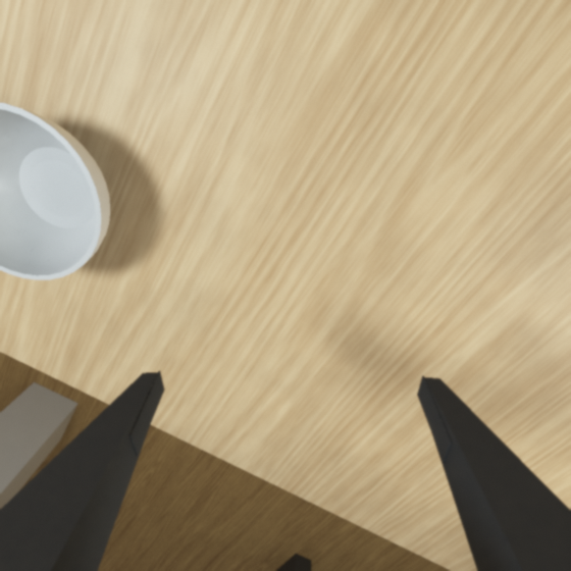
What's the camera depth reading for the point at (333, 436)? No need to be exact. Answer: Maybe 12 inches.
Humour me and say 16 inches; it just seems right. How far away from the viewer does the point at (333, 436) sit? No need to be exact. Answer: It's 12 inches away.
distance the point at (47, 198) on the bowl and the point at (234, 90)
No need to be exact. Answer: Straight line: 6 inches.
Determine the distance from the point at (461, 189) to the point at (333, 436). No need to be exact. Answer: About 9 inches apart.
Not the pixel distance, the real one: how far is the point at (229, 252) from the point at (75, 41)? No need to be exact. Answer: About 6 inches, straight-line.
